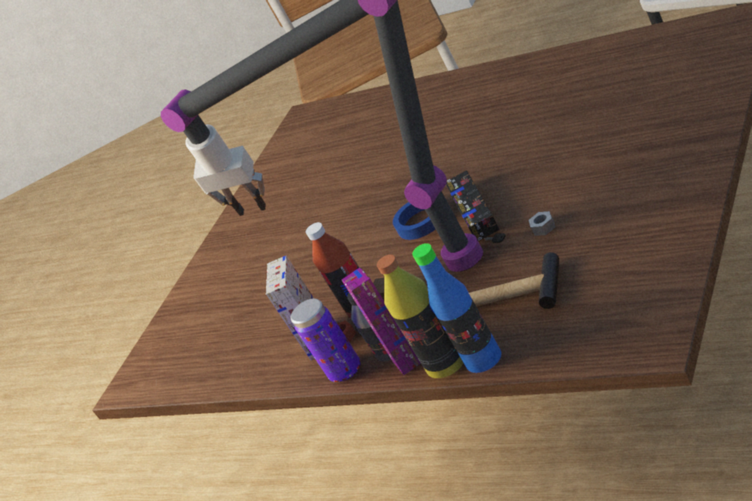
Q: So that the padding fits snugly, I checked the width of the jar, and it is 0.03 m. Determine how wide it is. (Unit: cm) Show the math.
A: Actual span = 3.0 cm (given)
No estimate is needed, so the answer is 3.0 cm.
